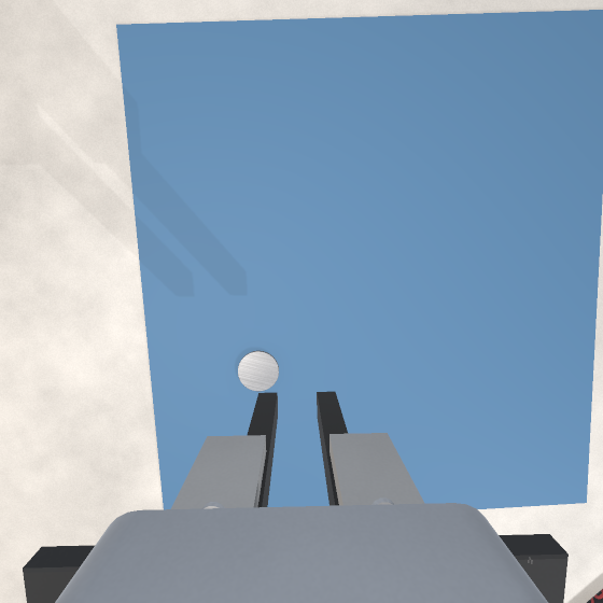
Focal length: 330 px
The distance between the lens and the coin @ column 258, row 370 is 8 inches.
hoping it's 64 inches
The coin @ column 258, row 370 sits 8 inches from the camera.
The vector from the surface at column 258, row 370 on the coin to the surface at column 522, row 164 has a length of 8 inches.
